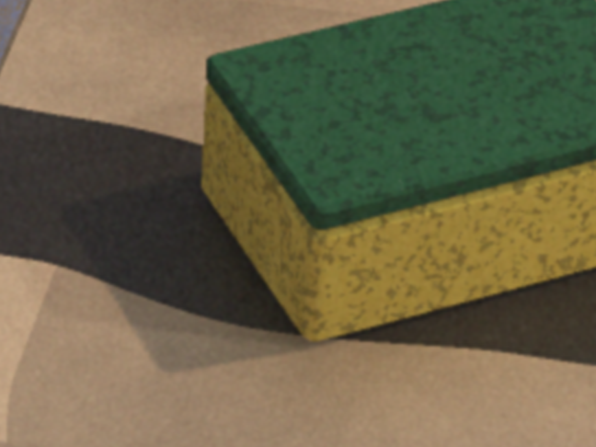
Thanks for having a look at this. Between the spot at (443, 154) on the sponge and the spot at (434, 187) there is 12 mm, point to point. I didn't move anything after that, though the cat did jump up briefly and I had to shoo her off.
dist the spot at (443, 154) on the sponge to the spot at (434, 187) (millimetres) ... 12
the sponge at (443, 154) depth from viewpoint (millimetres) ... 848
